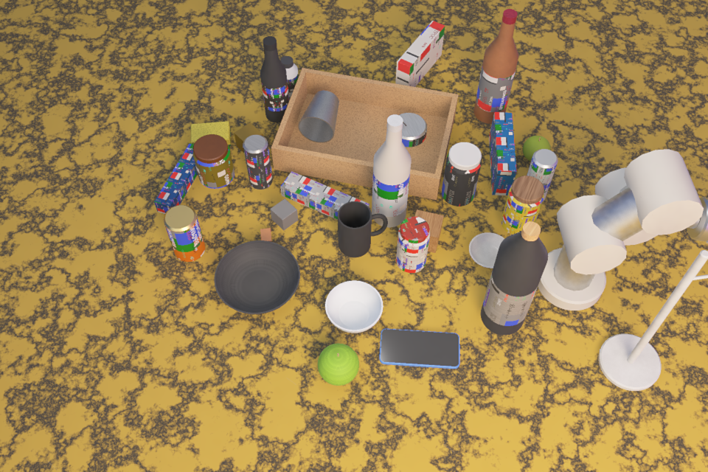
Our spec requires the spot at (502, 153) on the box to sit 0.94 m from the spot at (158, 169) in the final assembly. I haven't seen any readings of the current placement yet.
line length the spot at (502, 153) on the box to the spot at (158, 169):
0.78 m
